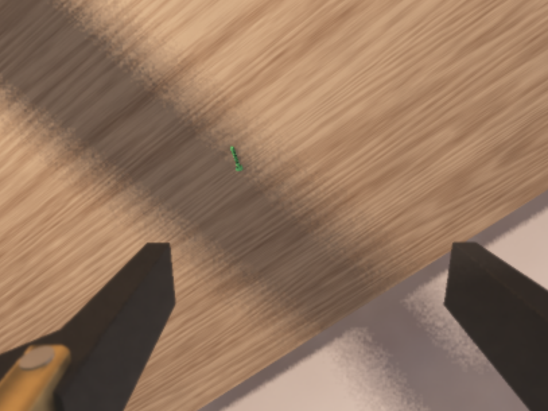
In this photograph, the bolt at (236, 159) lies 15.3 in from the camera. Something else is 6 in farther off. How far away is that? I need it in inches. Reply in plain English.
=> That would be 21.3 in.
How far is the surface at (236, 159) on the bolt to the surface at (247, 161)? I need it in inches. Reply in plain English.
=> It comes to 0.6 in.
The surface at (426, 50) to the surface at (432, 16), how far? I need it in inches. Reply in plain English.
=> 1.4 in
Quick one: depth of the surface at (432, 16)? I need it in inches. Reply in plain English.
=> The depth is 14 in.
